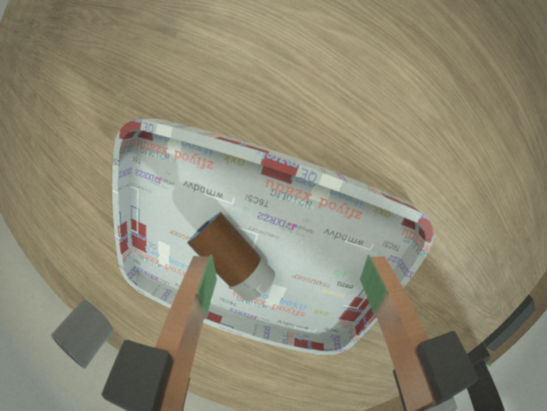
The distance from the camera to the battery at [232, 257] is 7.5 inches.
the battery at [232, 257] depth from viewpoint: 7.5 inches
